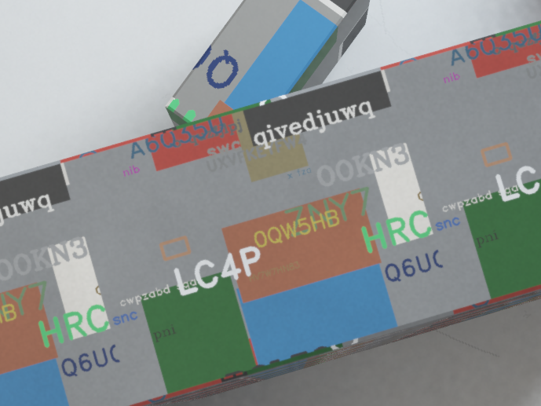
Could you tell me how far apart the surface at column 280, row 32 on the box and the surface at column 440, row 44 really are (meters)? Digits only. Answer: 0.104
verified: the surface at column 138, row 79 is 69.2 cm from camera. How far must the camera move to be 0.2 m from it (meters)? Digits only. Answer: 0.492
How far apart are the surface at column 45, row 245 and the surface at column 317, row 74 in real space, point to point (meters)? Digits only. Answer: 0.271
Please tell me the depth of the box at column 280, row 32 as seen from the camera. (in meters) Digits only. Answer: 0.607
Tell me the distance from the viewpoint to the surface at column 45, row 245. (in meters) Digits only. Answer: 0.393
